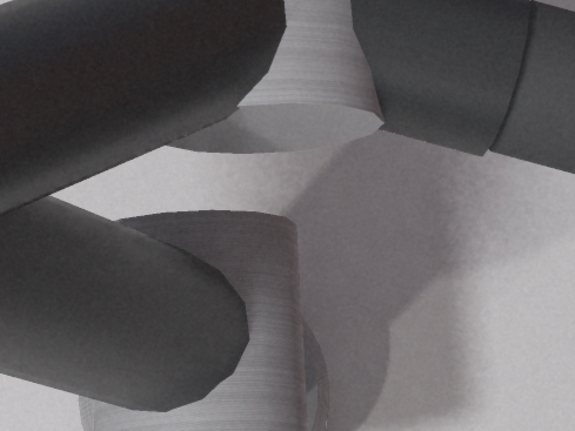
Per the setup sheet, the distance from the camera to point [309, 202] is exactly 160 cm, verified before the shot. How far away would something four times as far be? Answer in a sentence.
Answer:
That comes to 640 cm.
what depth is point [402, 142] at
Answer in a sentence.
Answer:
The depth is 160.6 cm.
